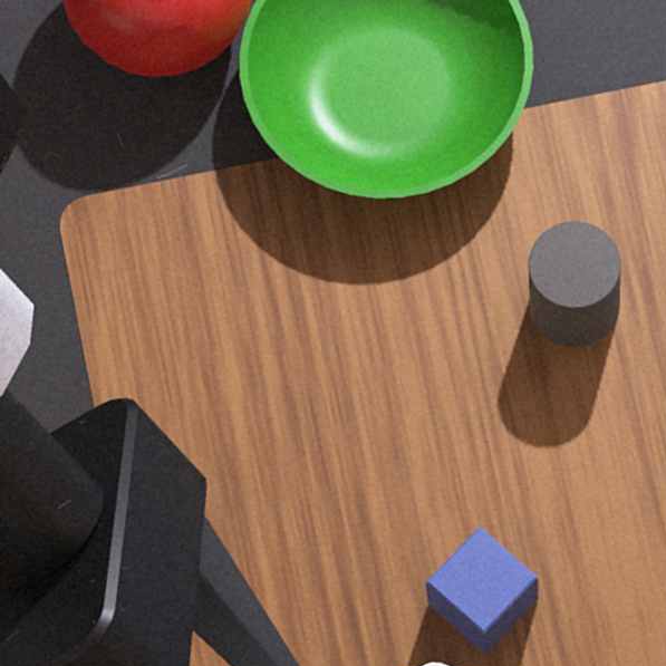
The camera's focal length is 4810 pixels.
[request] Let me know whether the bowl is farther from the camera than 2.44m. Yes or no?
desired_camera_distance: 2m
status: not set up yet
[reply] No
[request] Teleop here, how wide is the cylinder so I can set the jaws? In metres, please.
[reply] Around 0.03m
